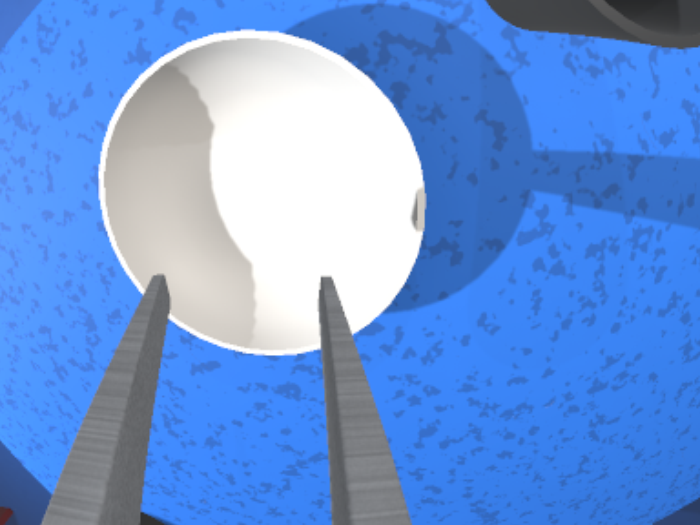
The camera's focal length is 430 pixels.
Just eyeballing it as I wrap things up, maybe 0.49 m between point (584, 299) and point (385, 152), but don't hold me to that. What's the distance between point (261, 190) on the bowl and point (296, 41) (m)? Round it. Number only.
0.07
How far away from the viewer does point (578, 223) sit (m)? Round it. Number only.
0.19
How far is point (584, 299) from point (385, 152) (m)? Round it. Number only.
0.14
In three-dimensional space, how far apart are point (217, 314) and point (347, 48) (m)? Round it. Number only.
0.14
